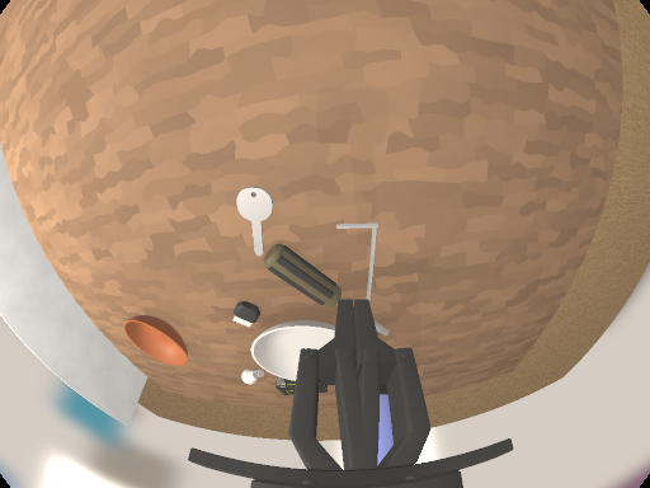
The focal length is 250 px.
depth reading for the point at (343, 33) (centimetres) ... 11
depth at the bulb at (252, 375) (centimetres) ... 30
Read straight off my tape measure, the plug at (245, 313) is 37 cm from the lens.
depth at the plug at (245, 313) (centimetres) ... 37
